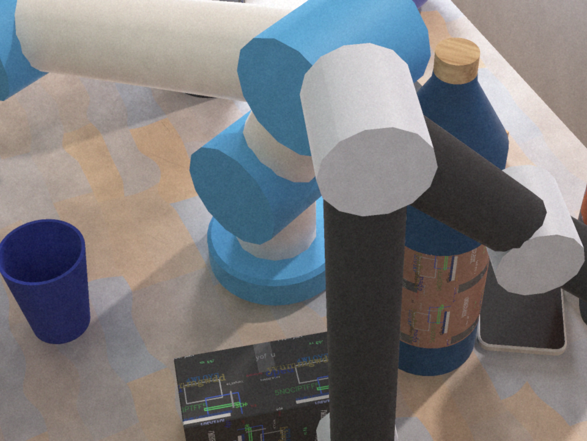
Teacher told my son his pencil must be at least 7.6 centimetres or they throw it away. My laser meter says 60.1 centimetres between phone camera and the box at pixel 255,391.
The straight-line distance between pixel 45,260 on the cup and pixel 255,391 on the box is 18.8 centimetres.
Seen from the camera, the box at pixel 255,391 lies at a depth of 60.1 centimetres.
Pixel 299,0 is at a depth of 96.4 centimetres.
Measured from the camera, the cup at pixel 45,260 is 70 centimetres away.
